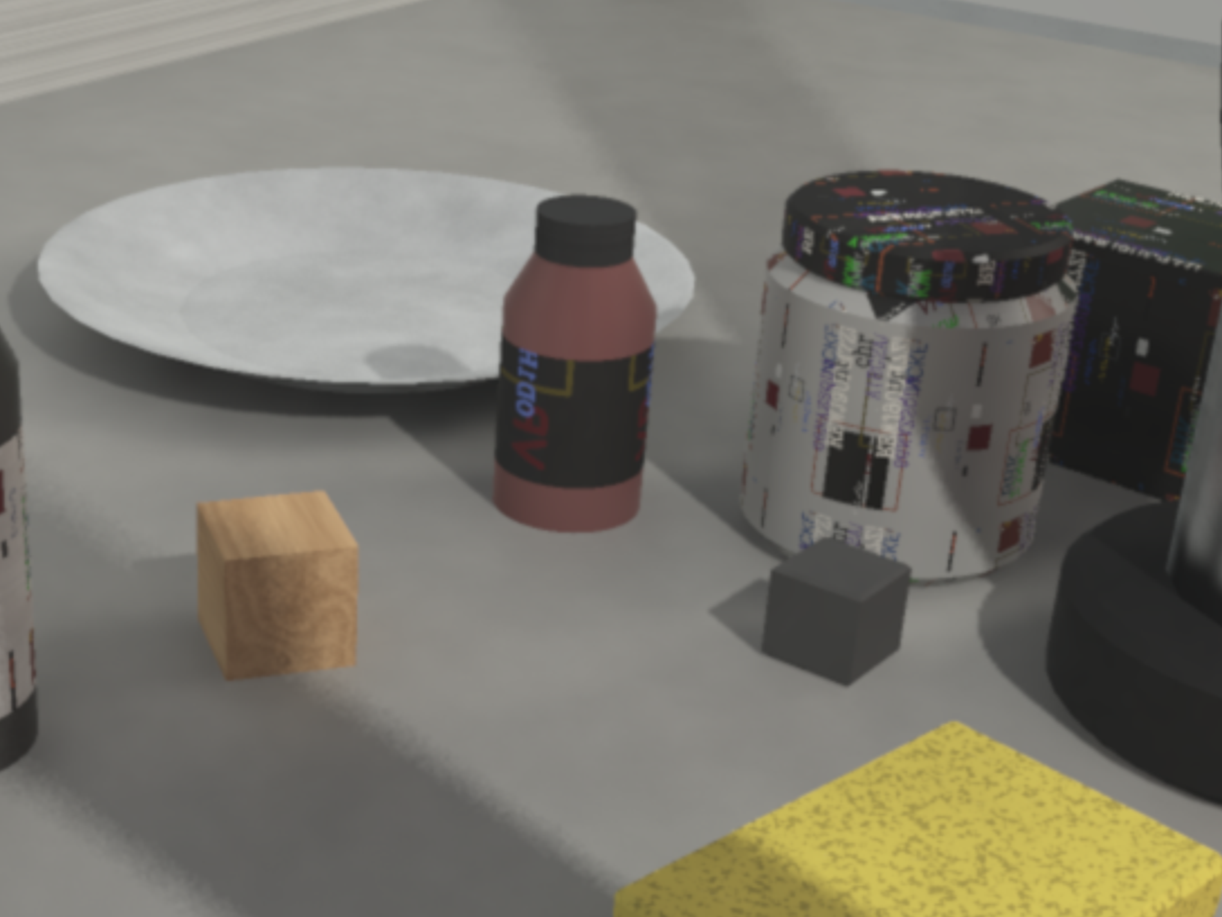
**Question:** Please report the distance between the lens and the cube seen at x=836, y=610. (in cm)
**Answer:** ~58 cm

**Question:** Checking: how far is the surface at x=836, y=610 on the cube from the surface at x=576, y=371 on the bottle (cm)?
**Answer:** ~11 cm

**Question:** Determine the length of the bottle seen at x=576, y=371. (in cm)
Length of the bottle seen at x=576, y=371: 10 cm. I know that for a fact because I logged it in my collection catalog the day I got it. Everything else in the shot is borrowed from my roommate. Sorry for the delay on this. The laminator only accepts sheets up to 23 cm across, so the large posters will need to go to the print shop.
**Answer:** 10 cm

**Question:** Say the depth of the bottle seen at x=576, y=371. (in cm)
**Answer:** ~63 cm

